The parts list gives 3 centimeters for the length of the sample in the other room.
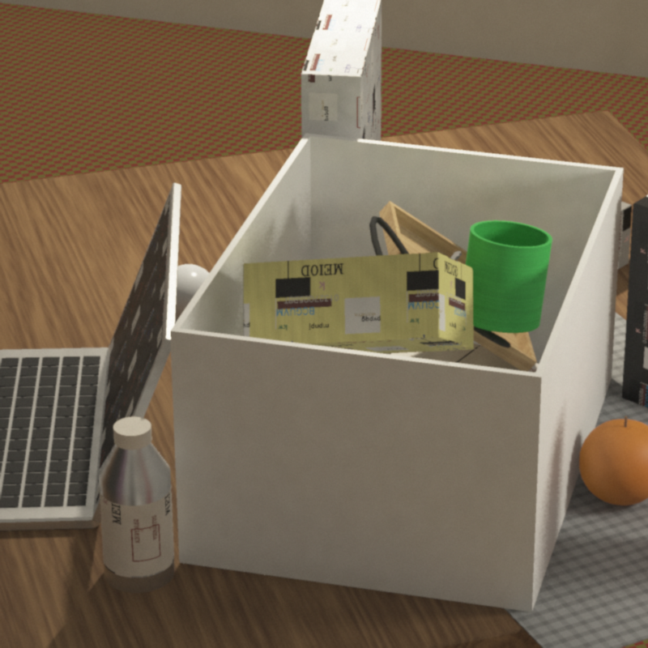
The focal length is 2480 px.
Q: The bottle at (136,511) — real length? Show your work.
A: Distance from the camera: about 201.2 cm
Endpoints: (131, 417), (140, 592)
Size in the image = sqrt((140 - 131)^2 + (592 - 417)^2) = 175 px
Physical size = distance from the camera * size in the image / focal length = 201.2 * 175 / 2480 = 14.2 cm
